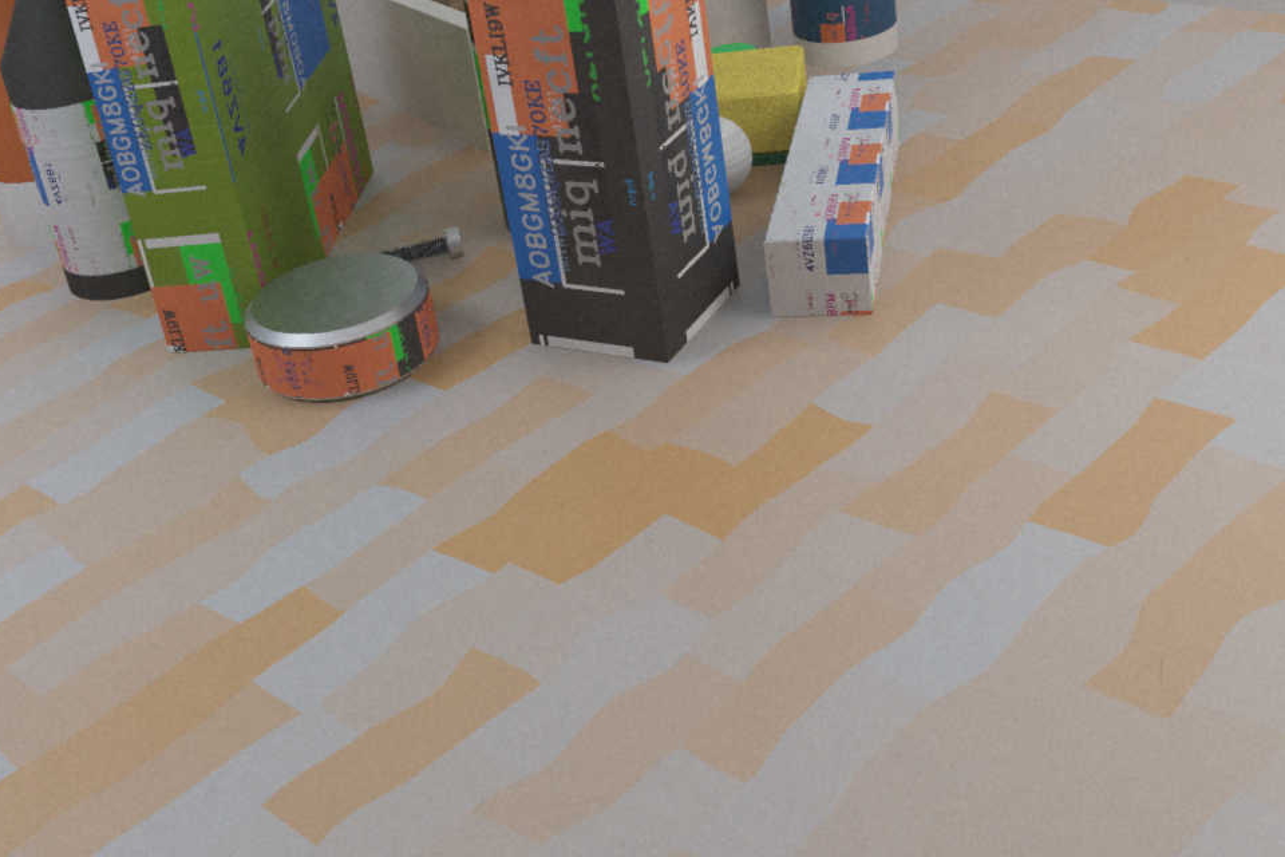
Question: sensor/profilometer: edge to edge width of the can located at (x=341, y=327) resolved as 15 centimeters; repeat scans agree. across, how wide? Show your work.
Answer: Physical size = 15.0 cm (from the question)
Answer: 15.0 cm
